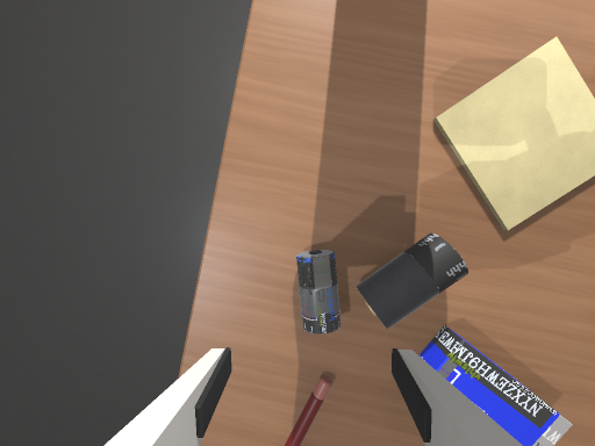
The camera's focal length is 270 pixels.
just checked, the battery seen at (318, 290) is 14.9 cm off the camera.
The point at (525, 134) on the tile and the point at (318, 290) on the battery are 15.4 cm apart.
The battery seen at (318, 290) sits 14.9 cm from the camera.
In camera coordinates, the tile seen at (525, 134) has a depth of 15.9 cm.
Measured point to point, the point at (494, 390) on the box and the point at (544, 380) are 5.1 cm apart.
